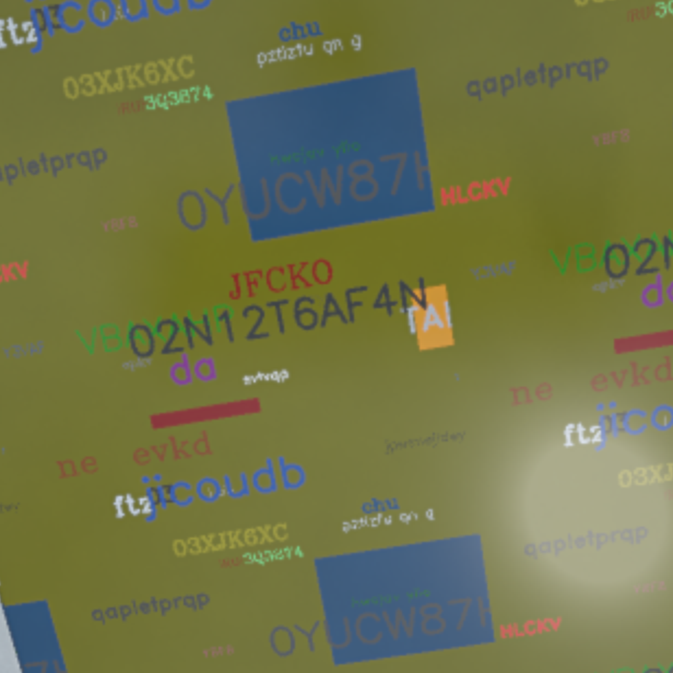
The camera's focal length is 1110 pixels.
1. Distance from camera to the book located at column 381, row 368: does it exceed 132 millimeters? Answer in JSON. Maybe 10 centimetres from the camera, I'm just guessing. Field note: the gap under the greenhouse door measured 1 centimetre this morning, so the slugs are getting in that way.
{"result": true}
